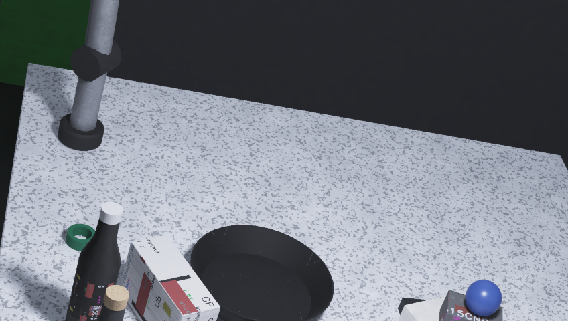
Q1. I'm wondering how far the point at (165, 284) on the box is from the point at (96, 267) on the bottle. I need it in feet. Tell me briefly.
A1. It comes to 0.4 ft.

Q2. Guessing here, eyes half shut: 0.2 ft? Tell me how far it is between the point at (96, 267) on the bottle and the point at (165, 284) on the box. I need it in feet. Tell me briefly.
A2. Around 0.4 ft, point to point.

